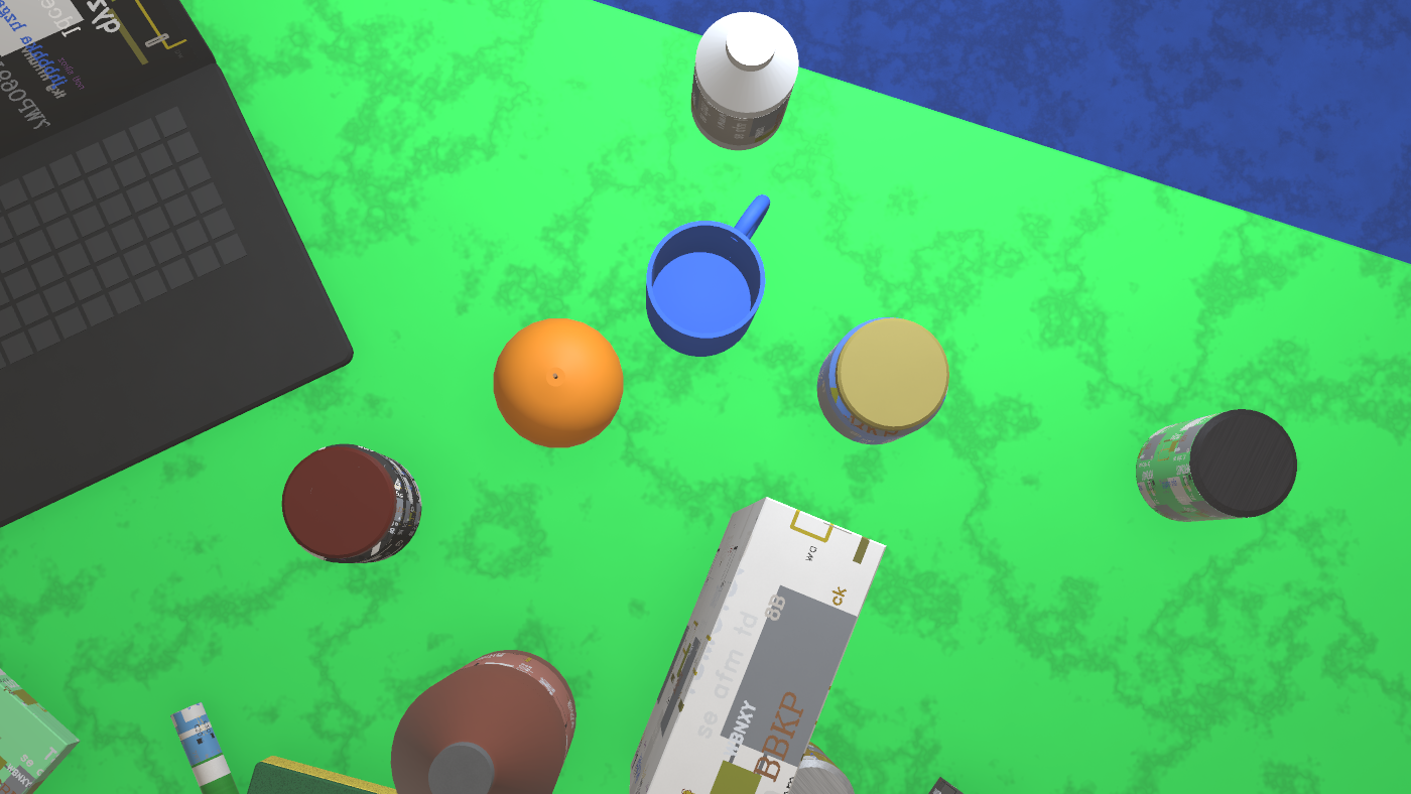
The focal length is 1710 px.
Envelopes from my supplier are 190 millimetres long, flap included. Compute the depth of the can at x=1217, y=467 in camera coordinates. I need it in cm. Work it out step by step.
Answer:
Actual size ≈ 6.4 cm
Edge pixels: (1212, 414), (1220, 519)
Size in pixels = sqrt((1220 - 1212)^2 + (519 - 414)^2) = 105 px
Depth = focal length * actual size / size in pixels = 1710 * 6.4 / 105 = 104.2 cm
